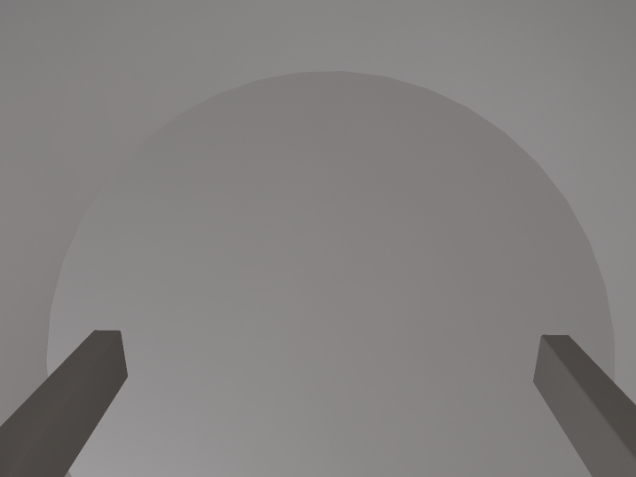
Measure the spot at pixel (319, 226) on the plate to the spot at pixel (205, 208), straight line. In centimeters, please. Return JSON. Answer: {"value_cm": 3.3}
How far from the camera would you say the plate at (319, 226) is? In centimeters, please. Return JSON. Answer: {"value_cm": 14.3}
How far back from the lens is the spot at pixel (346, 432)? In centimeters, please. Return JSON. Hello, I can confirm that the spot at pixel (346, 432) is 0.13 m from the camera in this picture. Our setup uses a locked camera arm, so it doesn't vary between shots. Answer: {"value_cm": 13}
